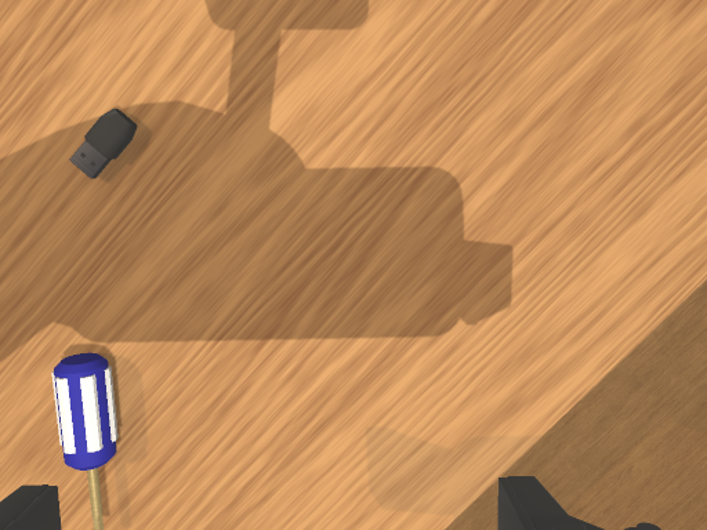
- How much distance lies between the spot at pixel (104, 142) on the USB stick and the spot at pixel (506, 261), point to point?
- 0.181 meters
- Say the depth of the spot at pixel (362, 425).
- 0.266 meters
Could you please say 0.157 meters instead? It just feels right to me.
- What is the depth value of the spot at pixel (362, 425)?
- 0.266 meters
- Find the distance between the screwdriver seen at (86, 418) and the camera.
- 0.241 meters
